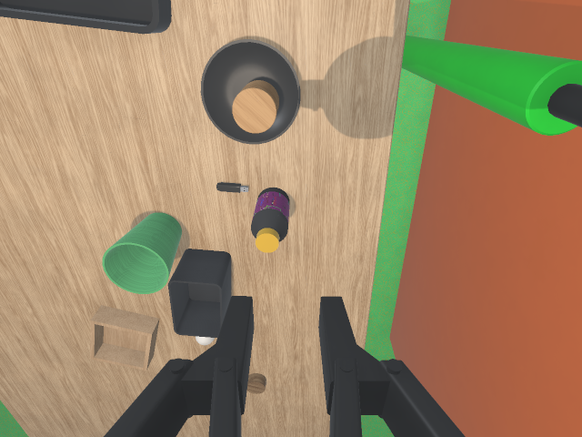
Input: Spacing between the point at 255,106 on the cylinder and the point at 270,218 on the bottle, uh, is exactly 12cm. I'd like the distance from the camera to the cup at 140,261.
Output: The distance from the camera to the cup at 140,261 is 45.2cm.
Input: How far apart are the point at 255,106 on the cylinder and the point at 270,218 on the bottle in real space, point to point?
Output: The Euclidean distance from the point at 255,106 on the cylinder to the point at 270,218 on the bottle measures 12cm.
